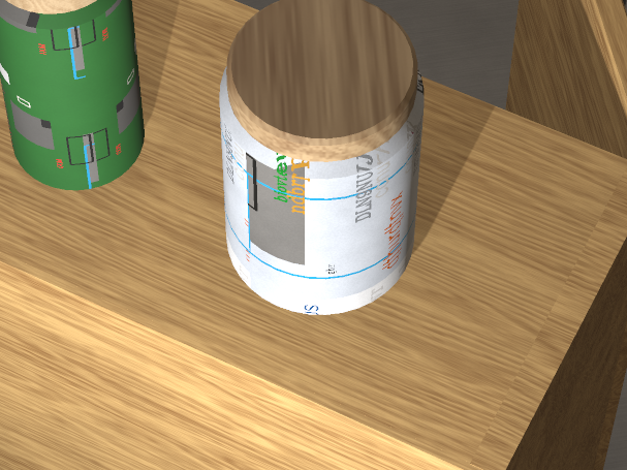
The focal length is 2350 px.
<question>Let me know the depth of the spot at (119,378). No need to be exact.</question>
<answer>The distance from the camera to the spot at (119,378) is 107 centimetres.</answer>
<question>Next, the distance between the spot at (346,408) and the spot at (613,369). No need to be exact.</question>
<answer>The direct distance between the spot at (346,408) and the spot at (613,369) works out to 25 centimetres.</answer>
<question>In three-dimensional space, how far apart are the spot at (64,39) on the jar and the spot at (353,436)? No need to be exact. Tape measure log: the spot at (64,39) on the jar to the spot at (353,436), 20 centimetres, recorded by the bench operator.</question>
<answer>Taking depth into account, the spot at (64,39) on the jar and the spot at (353,436) are 20 centimetres apart.</answer>
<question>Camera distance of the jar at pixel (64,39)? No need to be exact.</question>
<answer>The distance between the lens and the jar at pixel (64,39) is 91 centimetres.</answer>
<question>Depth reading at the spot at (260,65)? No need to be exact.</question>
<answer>The spot at (260,65) has a depth from the camera of 89 centimetres.</answer>
